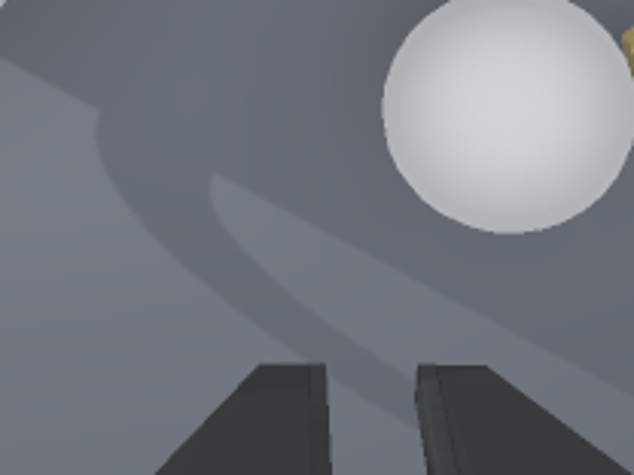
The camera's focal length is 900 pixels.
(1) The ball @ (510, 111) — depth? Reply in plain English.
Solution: Relative to the camera, the ball @ (510, 111) sits at a depth of 13.8 centimeters.
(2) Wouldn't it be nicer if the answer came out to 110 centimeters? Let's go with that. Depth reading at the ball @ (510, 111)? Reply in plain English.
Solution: The ball @ (510, 111) sits 13.8 centimeters from the camera.
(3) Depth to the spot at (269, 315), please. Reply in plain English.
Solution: Seen from the camera, the spot at (269, 315) lies at a depth of 21.2 centimeters.
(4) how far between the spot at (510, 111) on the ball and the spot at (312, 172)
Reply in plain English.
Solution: A straight line from the spot at (510, 111) on the ball to the spot at (312, 172) would be 6.1 centimeters long.
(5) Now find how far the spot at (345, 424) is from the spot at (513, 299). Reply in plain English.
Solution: As the crow flies, the spot at (513, 299) to the spot at (345, 424) is 5.3 centimeters.
